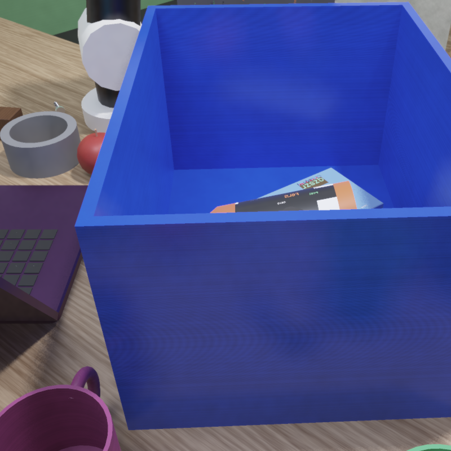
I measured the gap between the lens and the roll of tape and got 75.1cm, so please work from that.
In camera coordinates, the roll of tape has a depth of 75.1cm.
